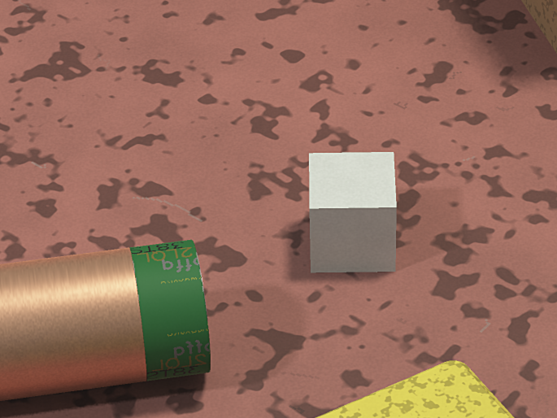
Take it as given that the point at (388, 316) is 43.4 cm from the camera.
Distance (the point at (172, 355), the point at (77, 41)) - 11.8 cm.
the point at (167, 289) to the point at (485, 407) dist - 6.5 cm.
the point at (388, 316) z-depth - 43.4 cm.
